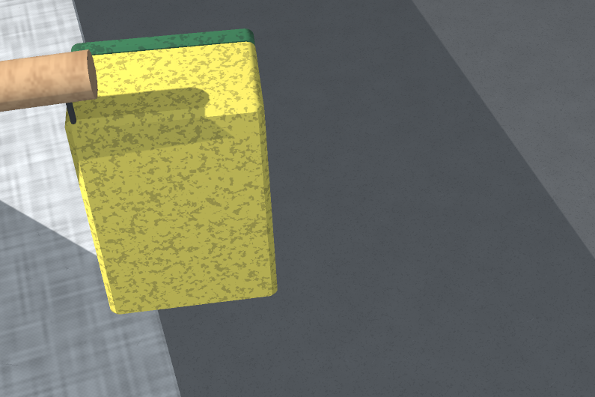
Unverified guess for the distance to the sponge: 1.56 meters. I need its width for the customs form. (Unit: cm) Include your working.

Distance from the camera ≈ 30.0 cm
Edge pixels: (78, 180), (267, 163)
Span in the image = sqrt((267 - 78)^2 + (180 - 163)^2) = 190 px
Focal length ≈ 1000 px
Actual span = distance from the camera * span in the image / focal length = 30.0 * 190 / 1000 = 5.7 cm
